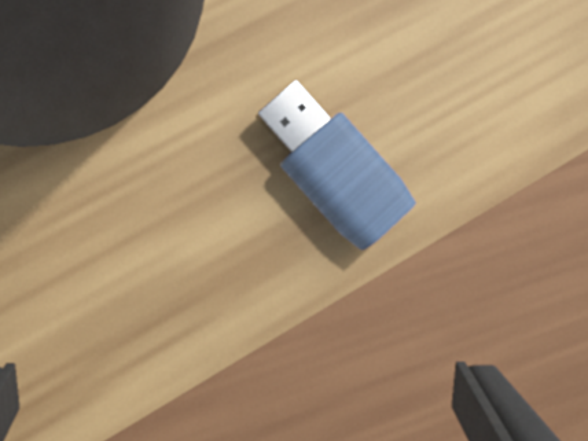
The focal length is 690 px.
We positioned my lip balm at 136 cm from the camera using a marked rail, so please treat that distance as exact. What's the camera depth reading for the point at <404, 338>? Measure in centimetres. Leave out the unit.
16.3
